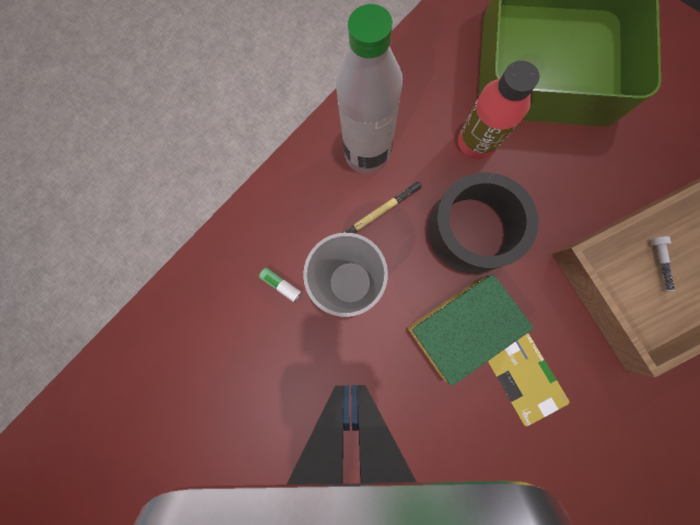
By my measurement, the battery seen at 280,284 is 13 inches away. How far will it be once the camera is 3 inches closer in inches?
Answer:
10 inches.
